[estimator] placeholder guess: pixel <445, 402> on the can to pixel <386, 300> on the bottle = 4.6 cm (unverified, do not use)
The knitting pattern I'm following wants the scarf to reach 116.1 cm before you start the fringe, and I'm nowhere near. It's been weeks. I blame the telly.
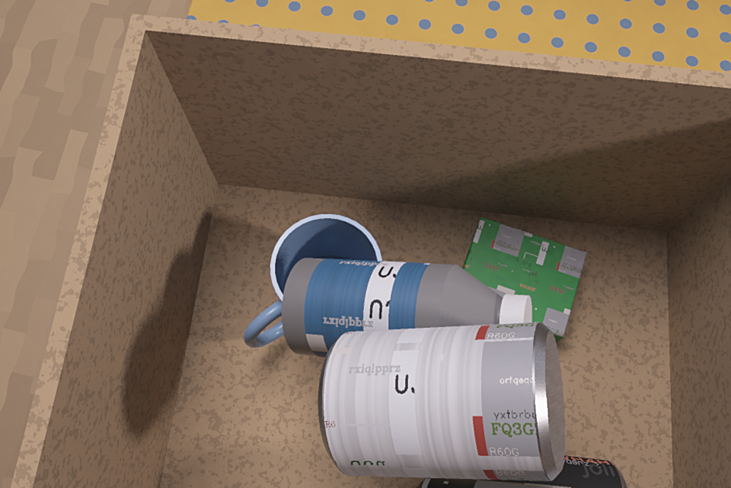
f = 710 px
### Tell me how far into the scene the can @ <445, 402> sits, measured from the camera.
32.2 cm

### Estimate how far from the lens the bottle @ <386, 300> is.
40 cm

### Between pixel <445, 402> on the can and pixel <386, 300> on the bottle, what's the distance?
9.1 cm

